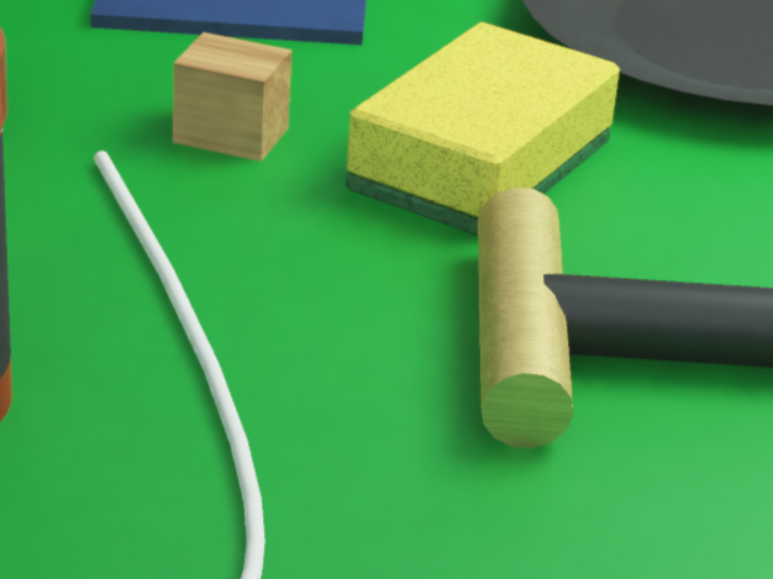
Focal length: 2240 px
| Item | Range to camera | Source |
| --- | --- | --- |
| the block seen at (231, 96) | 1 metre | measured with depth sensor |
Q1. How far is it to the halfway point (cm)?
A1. 50 centimetres

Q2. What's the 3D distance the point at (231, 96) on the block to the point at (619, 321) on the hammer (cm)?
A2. 22.8 centimetres

